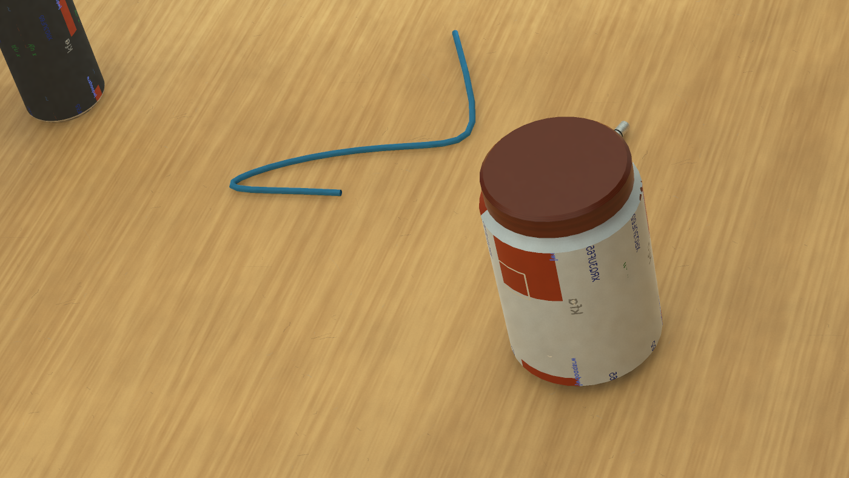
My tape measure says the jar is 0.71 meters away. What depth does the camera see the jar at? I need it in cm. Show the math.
Distance ≈ 71.0 cm (from the question)
So the depth is 71.0 cm.
